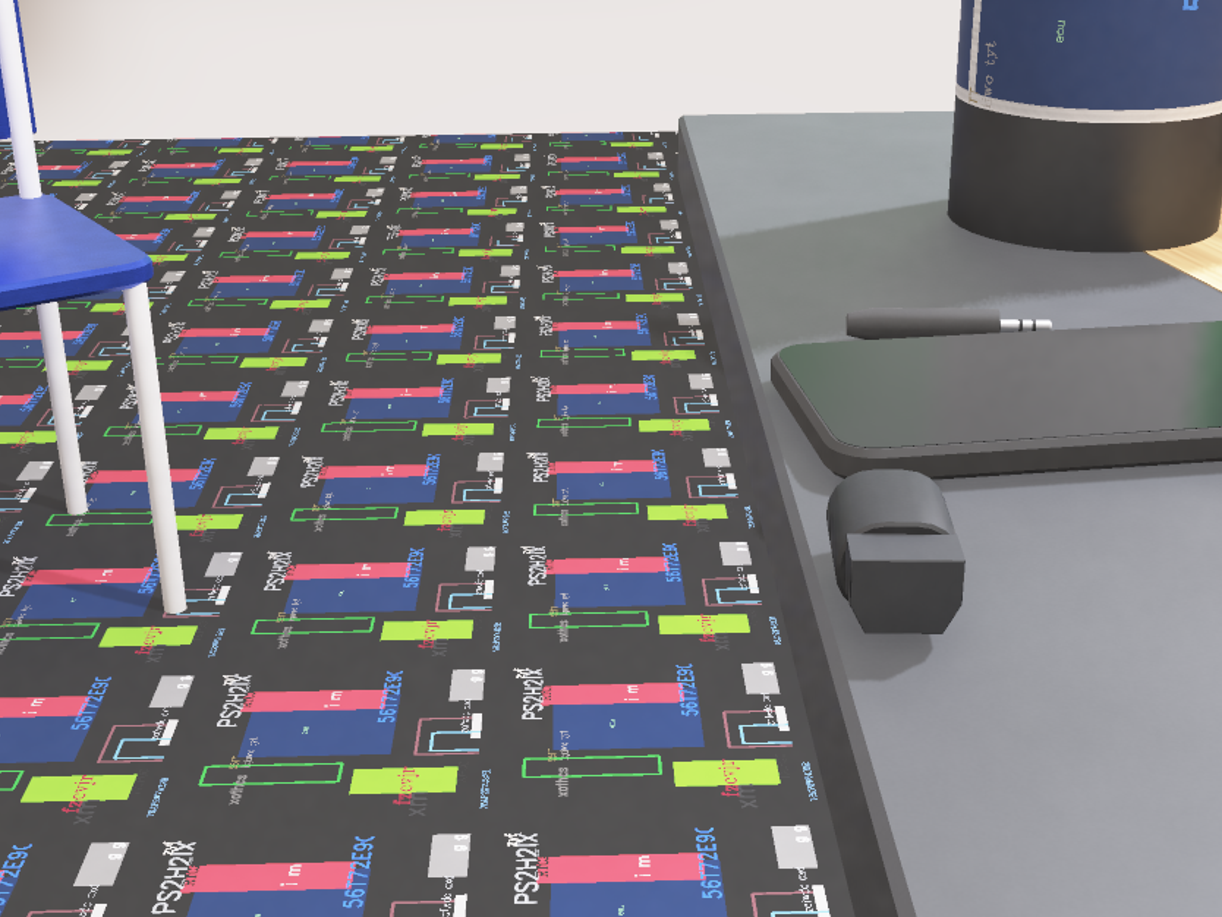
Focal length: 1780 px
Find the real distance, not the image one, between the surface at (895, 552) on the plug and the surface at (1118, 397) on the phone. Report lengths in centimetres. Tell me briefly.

Roughly 12 centimeters.

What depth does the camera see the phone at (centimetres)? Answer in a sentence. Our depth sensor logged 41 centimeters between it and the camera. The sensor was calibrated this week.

It's 41 centimeters.

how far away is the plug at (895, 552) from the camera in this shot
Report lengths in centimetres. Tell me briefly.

32 centimeters.

